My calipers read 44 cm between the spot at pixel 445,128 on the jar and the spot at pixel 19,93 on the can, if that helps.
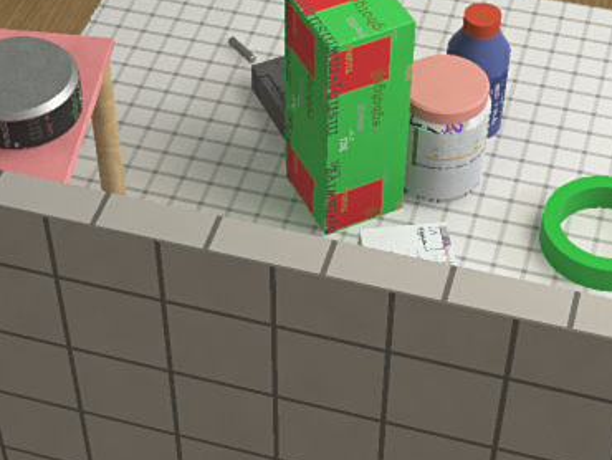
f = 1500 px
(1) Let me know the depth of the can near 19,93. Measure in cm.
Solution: 128.4
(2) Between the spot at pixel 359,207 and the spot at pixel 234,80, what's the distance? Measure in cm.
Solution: 26.5
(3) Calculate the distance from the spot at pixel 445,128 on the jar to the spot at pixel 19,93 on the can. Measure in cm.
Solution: 44
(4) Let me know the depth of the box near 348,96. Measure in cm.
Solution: 141.6
